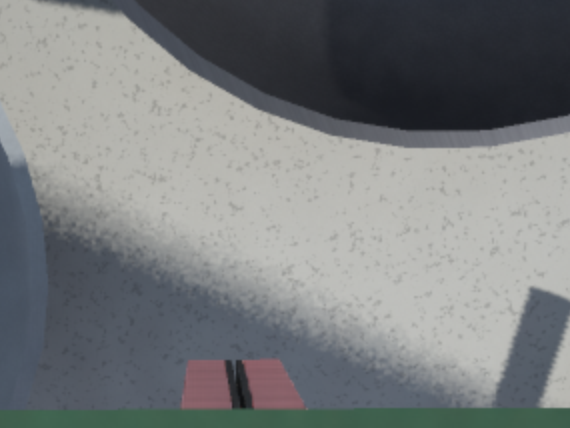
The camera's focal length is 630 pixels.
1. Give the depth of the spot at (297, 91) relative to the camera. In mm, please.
120 millimeters.
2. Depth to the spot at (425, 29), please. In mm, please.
144 millimeters.
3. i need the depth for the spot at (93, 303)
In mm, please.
161 millimeters.
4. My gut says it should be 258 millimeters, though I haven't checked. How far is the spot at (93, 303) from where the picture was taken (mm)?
161 millimeters.
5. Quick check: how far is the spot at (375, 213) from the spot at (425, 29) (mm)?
46 millimeters.
